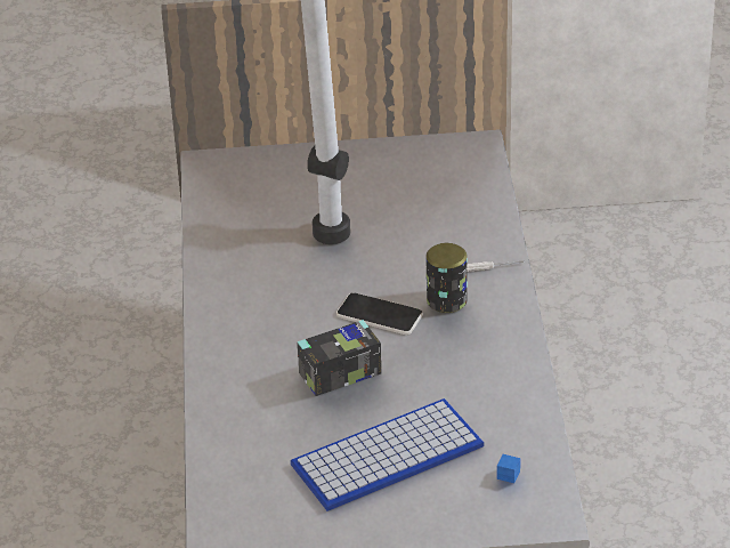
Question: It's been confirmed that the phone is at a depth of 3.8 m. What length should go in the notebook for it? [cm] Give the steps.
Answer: Distance ~ 380.0 cm (given)
Opposite edges: (342, 303), (416, 323)
Apparent span = sqrt((416 - 342)**2 + (323 - 303)**2) = 77 px
Focal length ~ 2180 px
Physical span = distance * apparent span / focal length = 380.0 * 77 / 2180 = 13.4 cm
